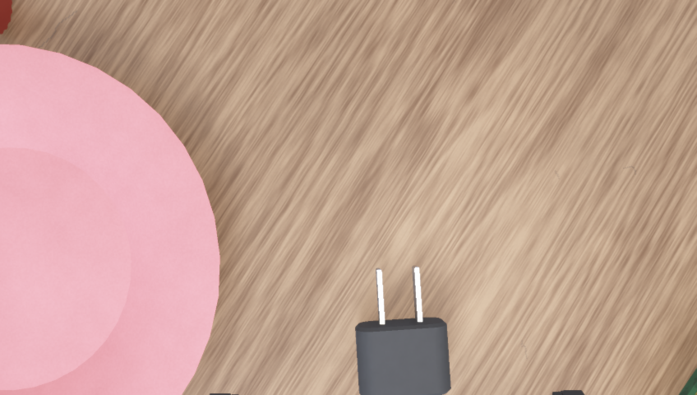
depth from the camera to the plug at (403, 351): 185 millimeters.
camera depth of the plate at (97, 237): 194 millimeters.
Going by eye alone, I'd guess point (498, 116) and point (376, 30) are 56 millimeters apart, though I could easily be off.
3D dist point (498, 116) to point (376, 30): 54 millimeters.
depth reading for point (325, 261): 201 millimeters.
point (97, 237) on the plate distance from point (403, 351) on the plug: 111 millimeters.
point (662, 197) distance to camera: 206 millimeters.
